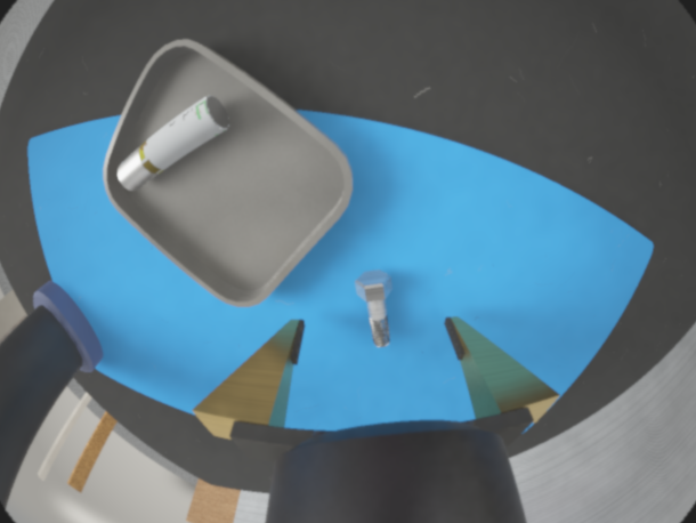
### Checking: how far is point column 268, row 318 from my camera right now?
about 0.12 m

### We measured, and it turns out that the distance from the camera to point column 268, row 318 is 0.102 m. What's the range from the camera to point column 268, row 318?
0.102 m

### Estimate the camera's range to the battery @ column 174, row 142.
about 0.058 m

